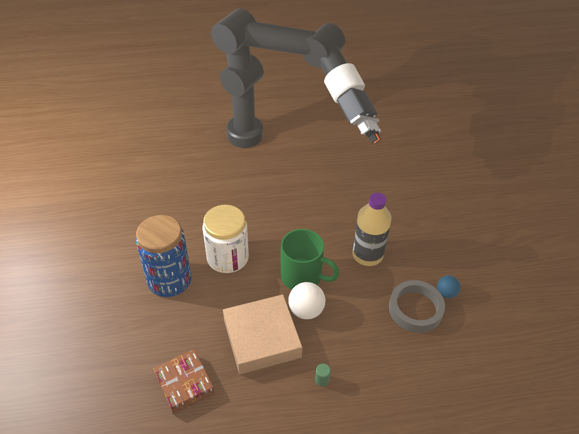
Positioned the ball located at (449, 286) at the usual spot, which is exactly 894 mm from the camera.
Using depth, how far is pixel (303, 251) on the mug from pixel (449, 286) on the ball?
About 219 mm.

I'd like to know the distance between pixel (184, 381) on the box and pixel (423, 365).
About 322 mm.

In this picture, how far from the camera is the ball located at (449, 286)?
894 mm.

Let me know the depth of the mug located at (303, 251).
About 943 mm.

